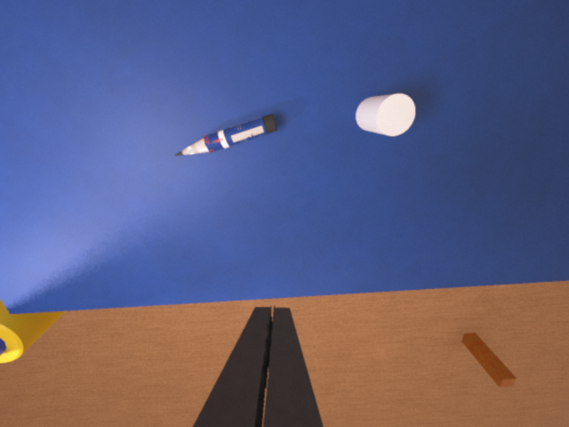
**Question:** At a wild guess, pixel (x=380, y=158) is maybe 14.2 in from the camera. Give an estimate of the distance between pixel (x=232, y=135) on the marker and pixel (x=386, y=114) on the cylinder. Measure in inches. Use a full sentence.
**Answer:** The distance from pixel (x=232, y=135) on the marker to pixel (x=386, y=114) on the cylinder is 6 in.

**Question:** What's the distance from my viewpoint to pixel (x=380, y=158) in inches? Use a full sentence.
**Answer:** The range from the camera to pixel (x=380, y=158) is 11.7 in.

